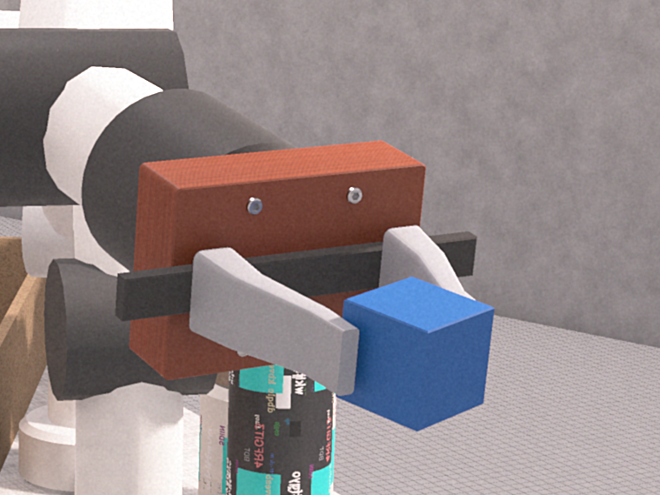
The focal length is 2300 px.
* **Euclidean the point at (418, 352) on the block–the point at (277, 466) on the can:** 21 inches
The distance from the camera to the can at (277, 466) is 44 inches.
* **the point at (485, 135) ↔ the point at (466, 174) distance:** 3.7 inches
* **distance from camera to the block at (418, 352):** 23.7 inches
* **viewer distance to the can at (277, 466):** 44 inches
